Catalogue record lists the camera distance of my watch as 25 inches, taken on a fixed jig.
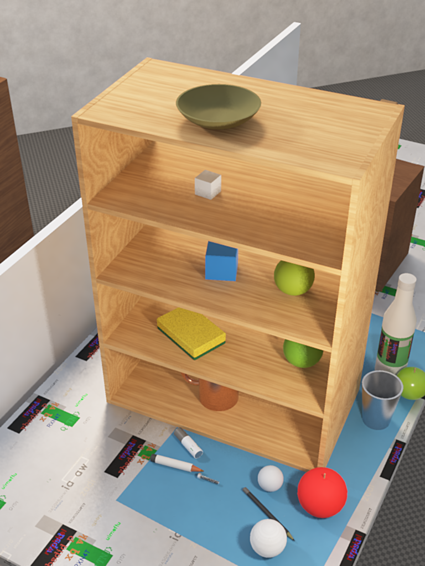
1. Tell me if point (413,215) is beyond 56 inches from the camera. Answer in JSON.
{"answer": true}
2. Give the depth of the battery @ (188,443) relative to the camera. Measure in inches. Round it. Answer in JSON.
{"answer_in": 55}
